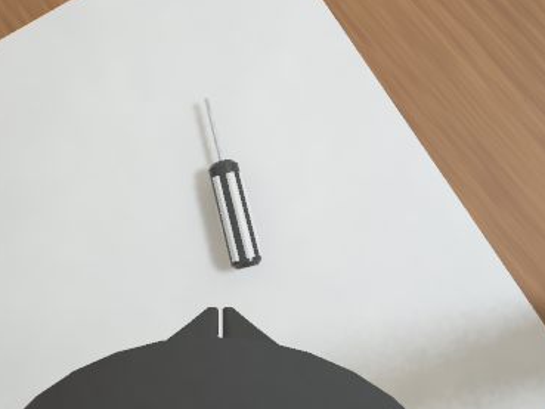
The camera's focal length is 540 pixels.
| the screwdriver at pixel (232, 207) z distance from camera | 35 centimeters |
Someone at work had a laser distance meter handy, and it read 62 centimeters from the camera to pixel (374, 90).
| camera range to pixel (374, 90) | 62 centimeters |
